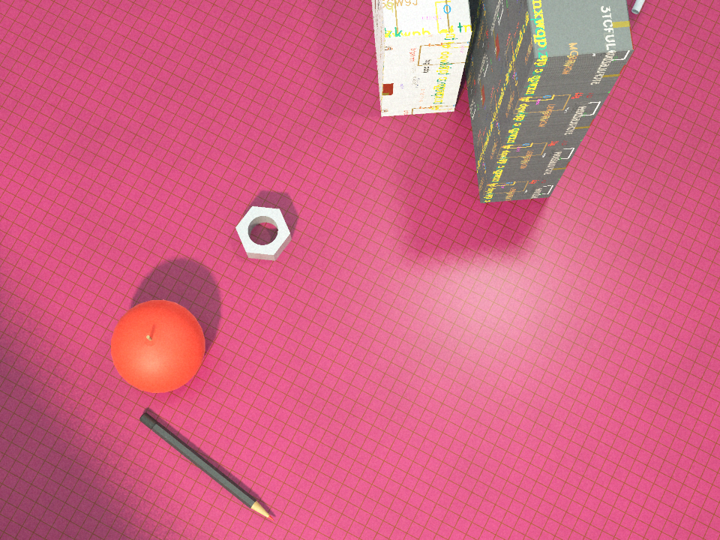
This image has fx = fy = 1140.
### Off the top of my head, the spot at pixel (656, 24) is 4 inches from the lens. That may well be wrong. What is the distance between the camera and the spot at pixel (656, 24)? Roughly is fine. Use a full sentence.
The spot at pixel (656, 24) has a depth from the camera of 39 inches.

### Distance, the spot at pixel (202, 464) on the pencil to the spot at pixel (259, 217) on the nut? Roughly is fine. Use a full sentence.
The segment joining the spot at pixel (202, 464) on the pencil and the spot at pixel (259, 217) on the nut has a length of 8 inches.

